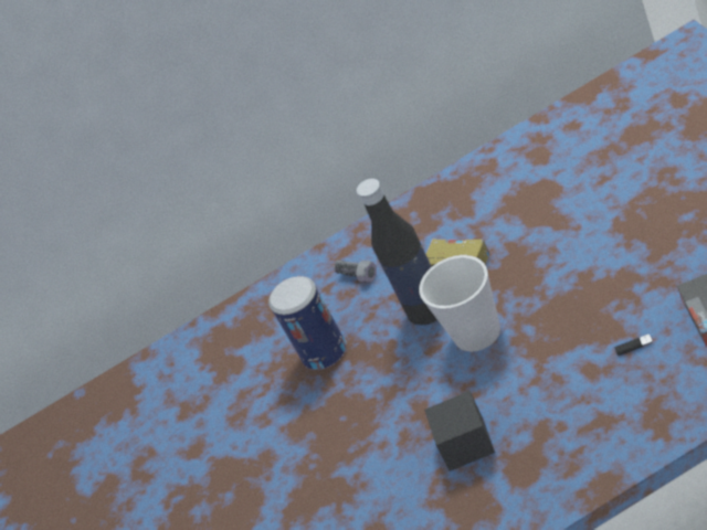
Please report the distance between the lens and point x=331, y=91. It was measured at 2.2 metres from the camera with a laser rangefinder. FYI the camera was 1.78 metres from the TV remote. 2.2 metres.
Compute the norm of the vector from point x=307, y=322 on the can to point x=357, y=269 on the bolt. Around 0.15 metres.
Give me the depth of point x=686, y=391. Around 1.71 metres.
